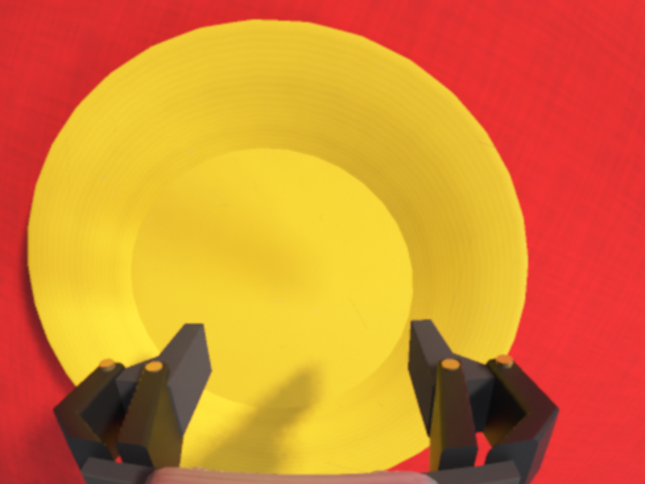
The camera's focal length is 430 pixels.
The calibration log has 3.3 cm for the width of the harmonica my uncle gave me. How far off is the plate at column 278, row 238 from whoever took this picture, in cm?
15.5

